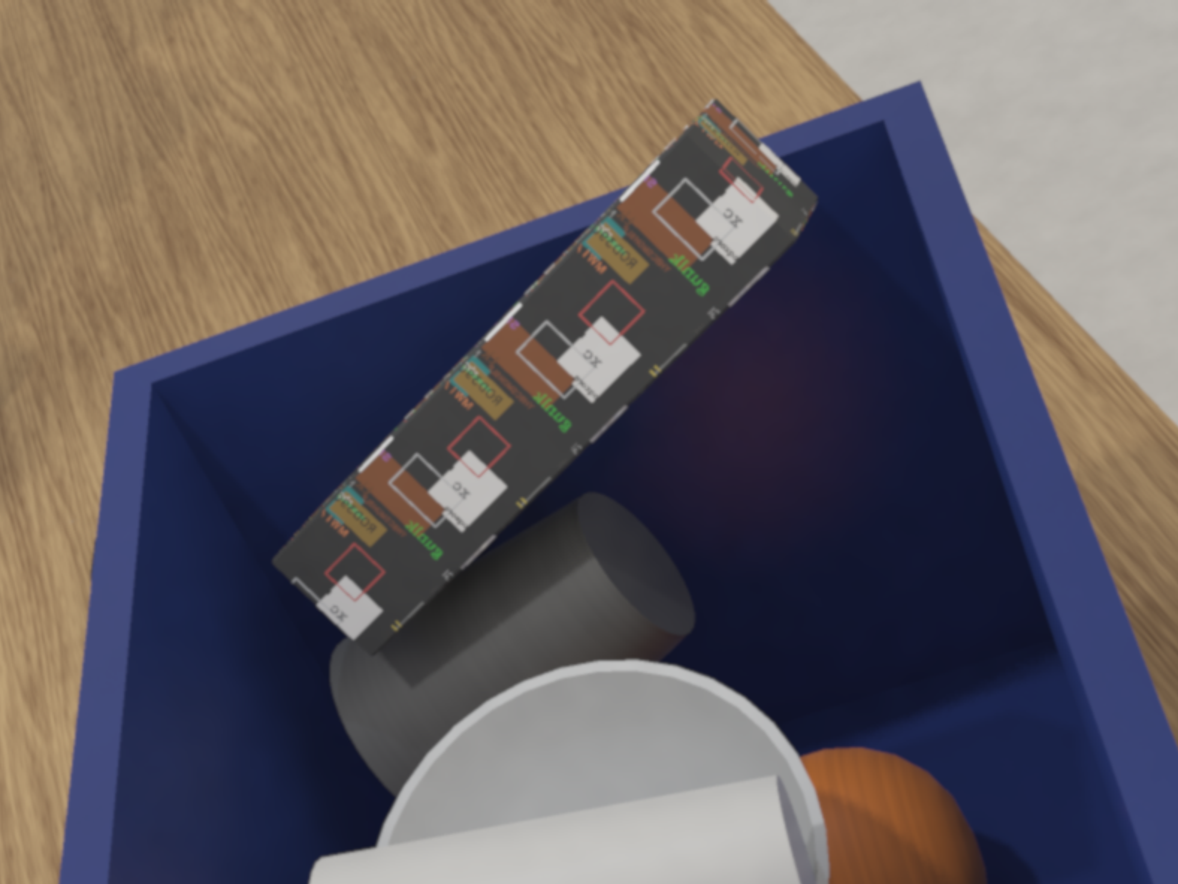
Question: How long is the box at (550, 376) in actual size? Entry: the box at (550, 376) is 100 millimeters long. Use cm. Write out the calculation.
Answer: Real span ≈ 10.0 cm (from the question)
Answer: 10.0 cm
